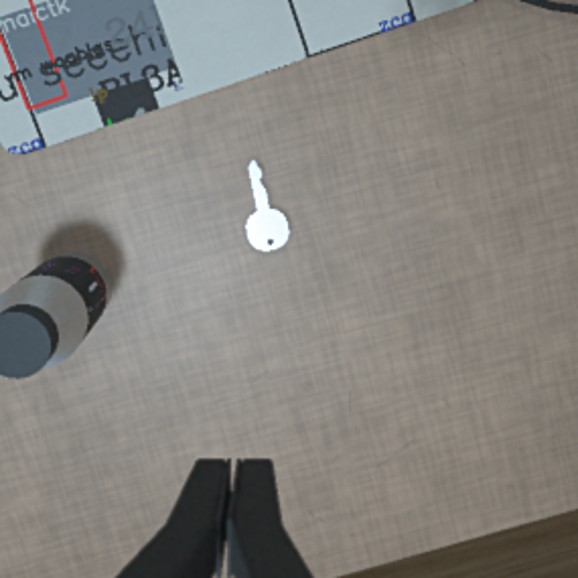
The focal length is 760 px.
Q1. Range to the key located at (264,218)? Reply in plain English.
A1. 422 mm or so.

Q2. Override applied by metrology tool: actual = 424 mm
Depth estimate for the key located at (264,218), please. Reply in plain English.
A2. 424 mm, going by the figure you gave.

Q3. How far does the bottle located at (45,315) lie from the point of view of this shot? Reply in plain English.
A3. The depth is 342 mm.

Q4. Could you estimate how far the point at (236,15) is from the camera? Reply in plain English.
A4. That's 399 mm.

